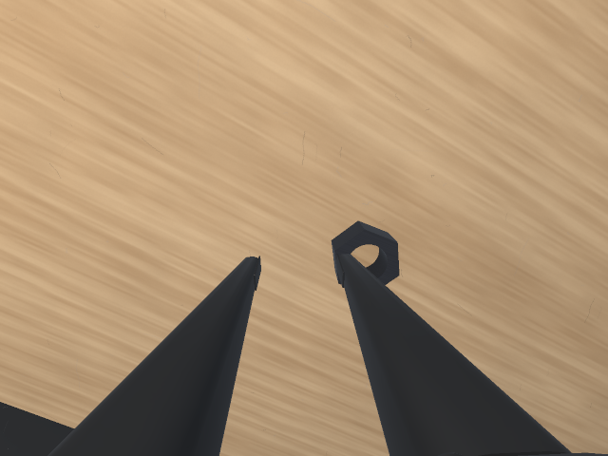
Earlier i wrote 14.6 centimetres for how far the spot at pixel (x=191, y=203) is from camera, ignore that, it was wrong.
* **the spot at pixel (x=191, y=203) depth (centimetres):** 18.9
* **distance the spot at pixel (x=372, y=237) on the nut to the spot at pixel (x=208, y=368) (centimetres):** 13
